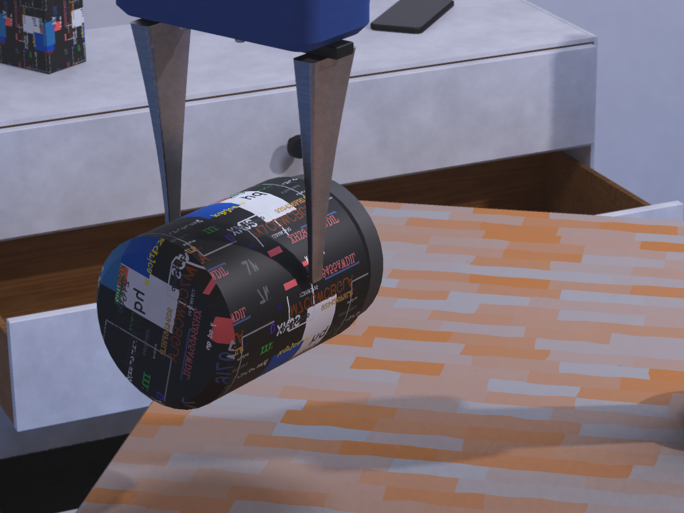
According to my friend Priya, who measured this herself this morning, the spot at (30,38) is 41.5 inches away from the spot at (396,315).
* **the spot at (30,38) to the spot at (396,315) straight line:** 41.5 inches.
